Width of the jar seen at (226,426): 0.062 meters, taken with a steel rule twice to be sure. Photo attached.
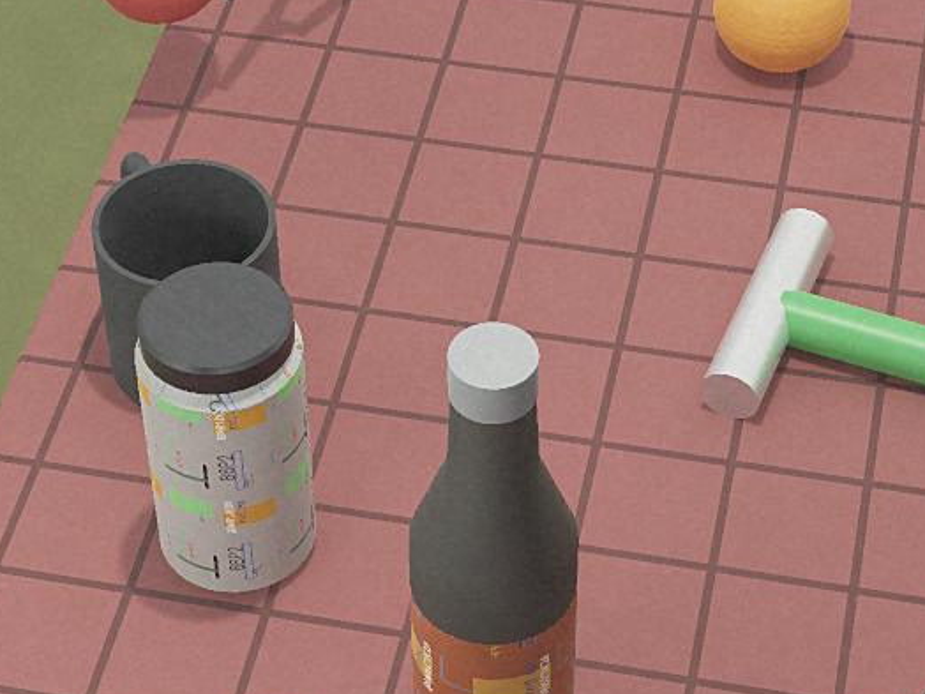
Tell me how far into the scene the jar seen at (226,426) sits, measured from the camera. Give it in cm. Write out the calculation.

True size = 6.2 cm (your figure)
Edges: (144, 437), (307, 417)
Apparent size = √((307 − 144)² + (437 − 417)²) = 164 px
Focal length ≈ 2710 px
Depth = focal length × true size / apparent size = 2710 × 6.2 / 164 = 102.5 cm
